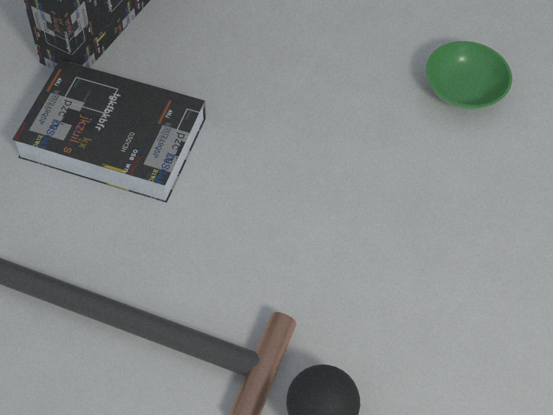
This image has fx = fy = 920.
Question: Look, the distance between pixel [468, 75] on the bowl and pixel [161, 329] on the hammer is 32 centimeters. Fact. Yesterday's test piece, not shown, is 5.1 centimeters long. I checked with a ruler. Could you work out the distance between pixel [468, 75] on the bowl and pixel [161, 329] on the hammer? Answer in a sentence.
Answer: The distance from pixel [468, 75] on the bowl to pixel [161, 329] on the hammer is 32 centimeters.

